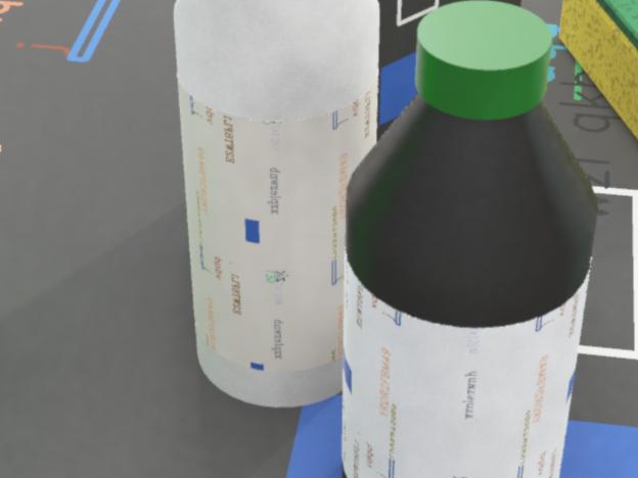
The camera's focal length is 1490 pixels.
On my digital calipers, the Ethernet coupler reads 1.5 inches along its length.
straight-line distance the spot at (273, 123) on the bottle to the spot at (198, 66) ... 1 inch
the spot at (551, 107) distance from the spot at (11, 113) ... 8.3 inches
